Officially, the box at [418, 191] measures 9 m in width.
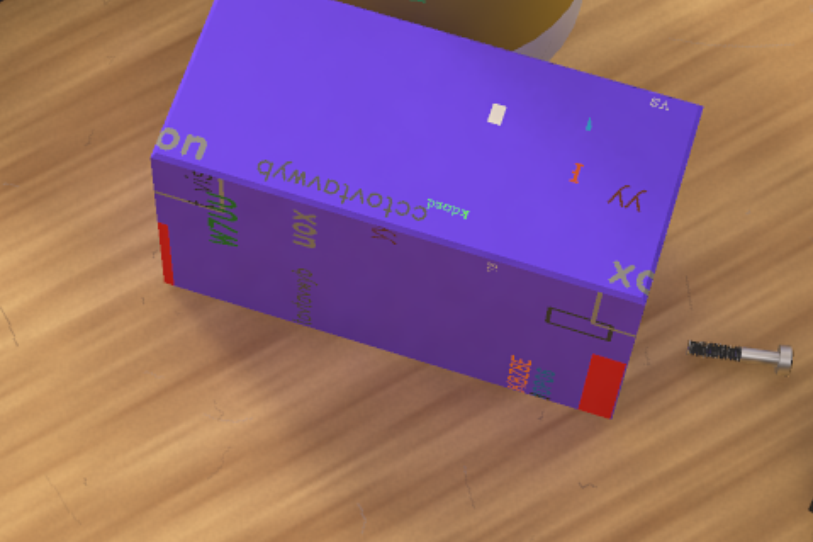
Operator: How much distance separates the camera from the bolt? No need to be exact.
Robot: about 46 cm
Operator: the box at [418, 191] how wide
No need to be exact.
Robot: That 9 m doesn't fit this picture. I'd estimate 9 cm.
